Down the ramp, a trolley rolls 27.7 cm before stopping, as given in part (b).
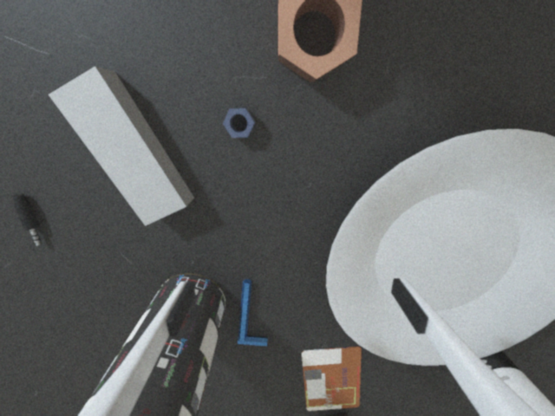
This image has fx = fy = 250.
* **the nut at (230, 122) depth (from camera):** 14.7 cm
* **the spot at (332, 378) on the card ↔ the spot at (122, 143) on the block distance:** 26.4 cm
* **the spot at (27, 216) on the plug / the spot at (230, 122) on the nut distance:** 15.3 cm
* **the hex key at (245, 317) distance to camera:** 20.3 cm
